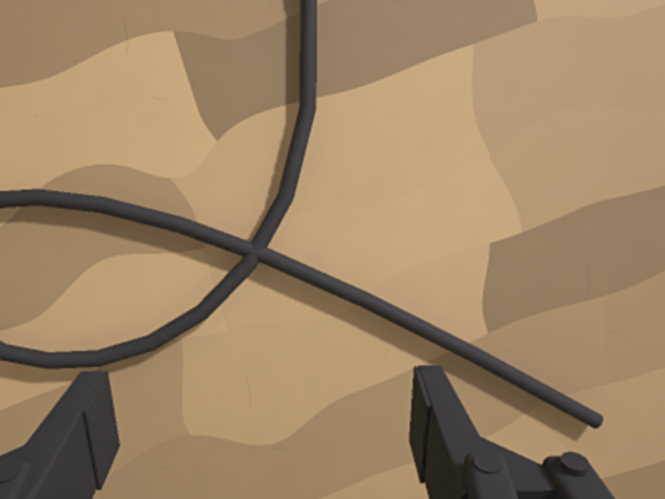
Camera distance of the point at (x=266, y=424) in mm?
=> 239
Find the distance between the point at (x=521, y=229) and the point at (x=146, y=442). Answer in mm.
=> 181
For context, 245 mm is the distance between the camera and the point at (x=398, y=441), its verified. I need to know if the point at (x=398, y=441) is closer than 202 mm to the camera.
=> No.
